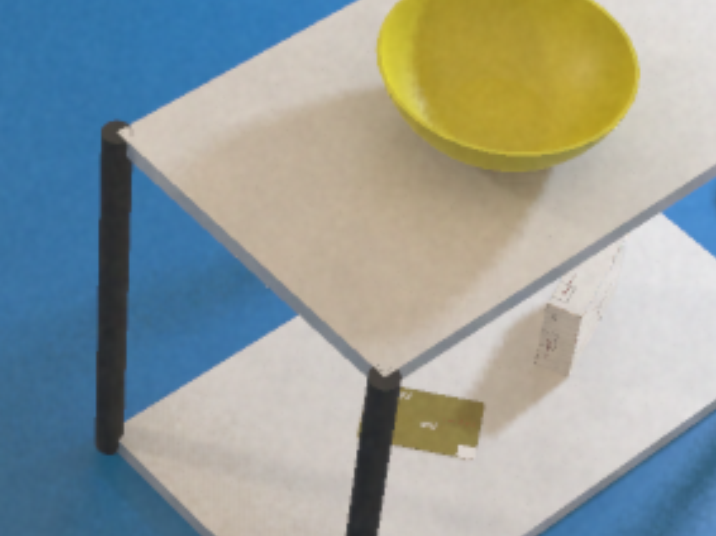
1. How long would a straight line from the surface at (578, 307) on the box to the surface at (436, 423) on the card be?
Looks like 0.13 meters.
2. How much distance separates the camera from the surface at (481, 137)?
Depth: 1.74 meters.
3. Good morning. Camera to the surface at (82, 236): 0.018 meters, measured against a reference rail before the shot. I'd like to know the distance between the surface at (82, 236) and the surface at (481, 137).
The distance is about 0.45 meters.
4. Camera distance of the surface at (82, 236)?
0.018 meters can't be right. It looks like about 2.08 meters.
